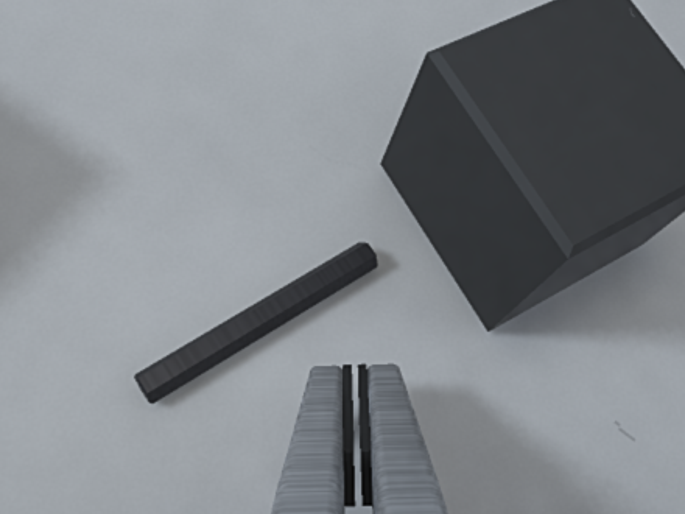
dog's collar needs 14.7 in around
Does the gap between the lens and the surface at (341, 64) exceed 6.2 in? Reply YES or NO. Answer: YES.
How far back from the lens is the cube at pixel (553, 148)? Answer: 5.4 in.
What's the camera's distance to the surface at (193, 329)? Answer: 6.3 in.
